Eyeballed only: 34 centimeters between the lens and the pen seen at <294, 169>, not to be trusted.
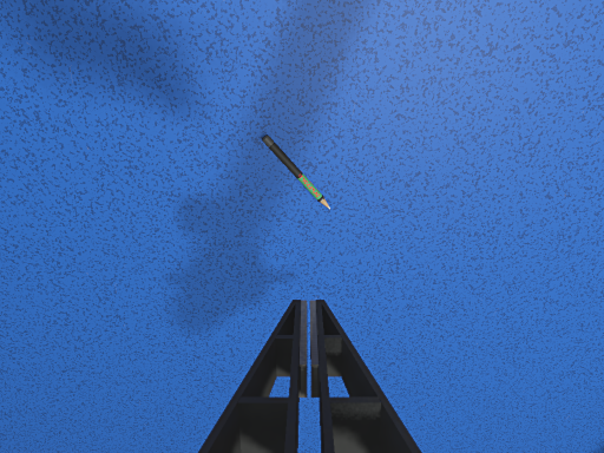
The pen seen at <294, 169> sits 32 centimeters from the camera.
